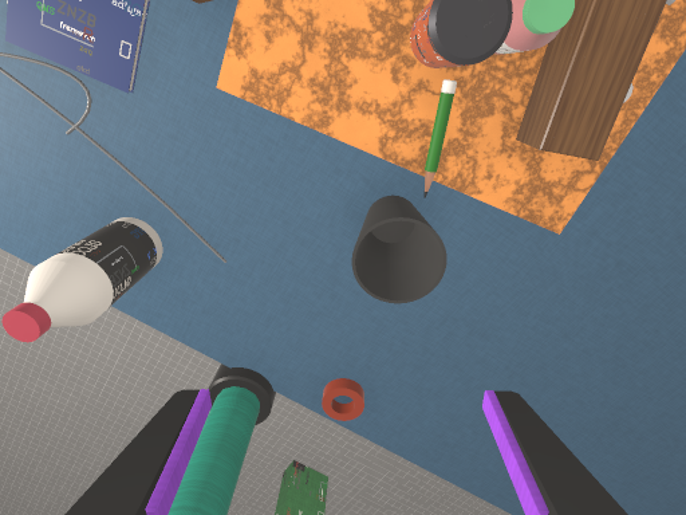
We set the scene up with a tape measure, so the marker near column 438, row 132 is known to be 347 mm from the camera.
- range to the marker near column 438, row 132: 347 mm
